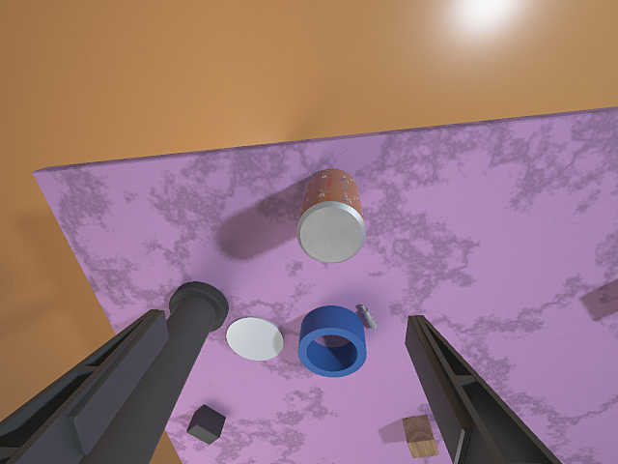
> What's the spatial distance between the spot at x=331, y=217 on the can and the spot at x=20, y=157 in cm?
177.3 centimeters.
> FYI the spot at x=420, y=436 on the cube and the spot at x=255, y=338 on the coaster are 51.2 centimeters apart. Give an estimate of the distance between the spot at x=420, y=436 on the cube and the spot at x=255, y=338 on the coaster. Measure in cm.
51.2 centimeters.
